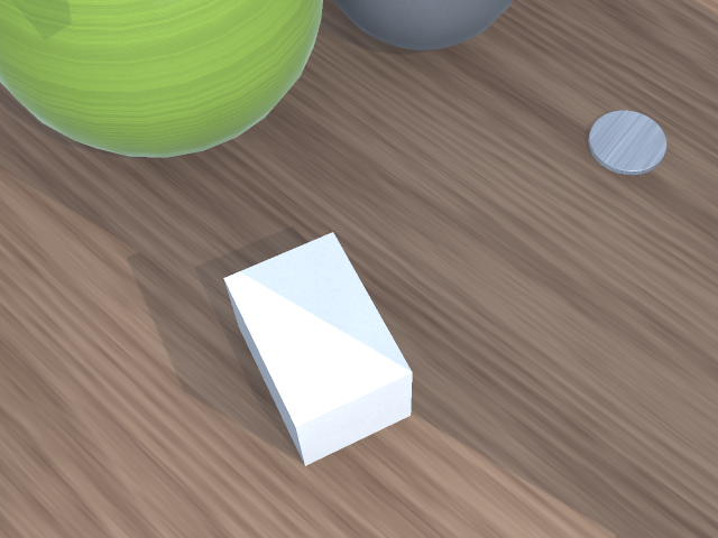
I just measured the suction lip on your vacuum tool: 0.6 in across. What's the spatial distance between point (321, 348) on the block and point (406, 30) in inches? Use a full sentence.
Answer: The Euclidean distance from point (321, 348) on the block to point (406, 30) measures 3.6 in.
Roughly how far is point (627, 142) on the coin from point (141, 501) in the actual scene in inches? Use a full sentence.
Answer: A string stretched from point (627, 142) on the coin to point (141, 501) would measure 5.9 in.
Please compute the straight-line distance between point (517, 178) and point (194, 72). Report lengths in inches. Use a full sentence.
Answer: In the real scene, point (517, 178) and point (194, 72) are separated by 3.5 in, point to point.
